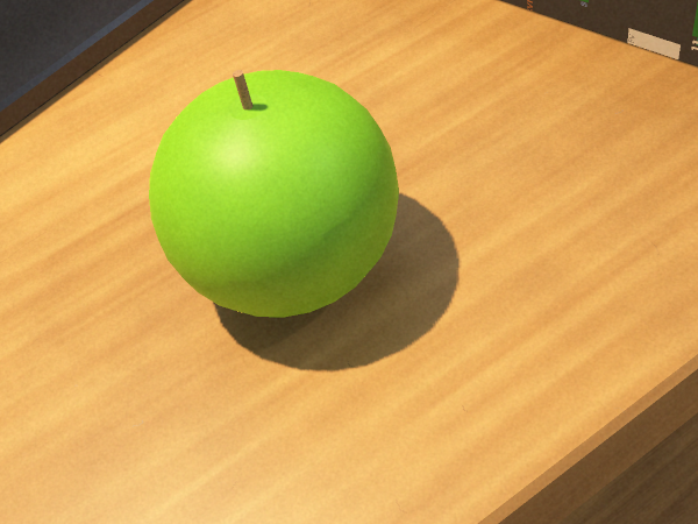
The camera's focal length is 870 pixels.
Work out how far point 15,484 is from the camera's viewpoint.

Around 8.5 inches

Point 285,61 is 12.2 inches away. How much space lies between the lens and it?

12.2 inches

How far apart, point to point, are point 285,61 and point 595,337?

Around 6 inches

